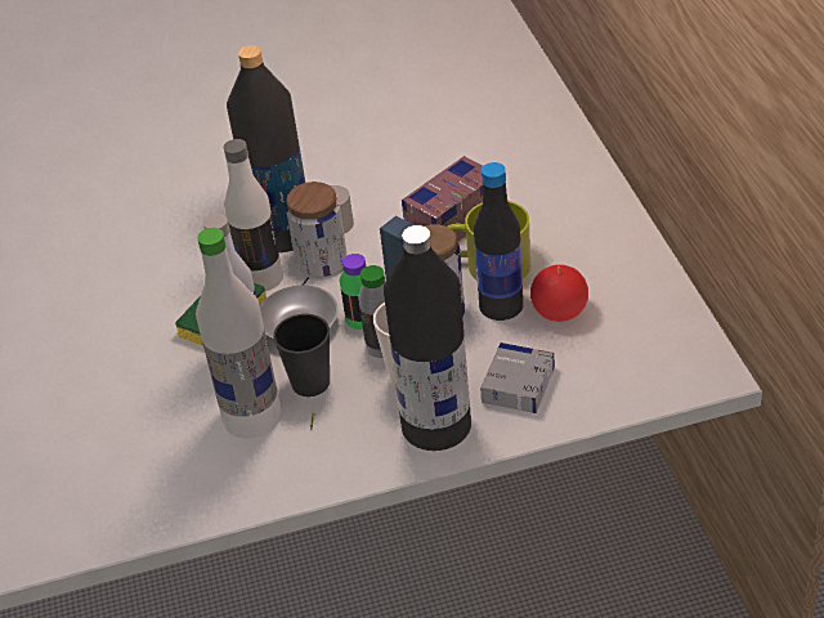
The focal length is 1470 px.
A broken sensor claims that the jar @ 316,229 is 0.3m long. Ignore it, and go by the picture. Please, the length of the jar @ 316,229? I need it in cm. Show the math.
Distance from the camera ≈ 202.6 cm
Endpoints: (308, 183), (324, 276)
Size in pixels = √((324 − 308)² + (276 − 183)²) = 94 px
Real size = distance from the camera × size in pixels ÷ focal length = 202.6 × 94 ÷ 1470 = 13.0 cm
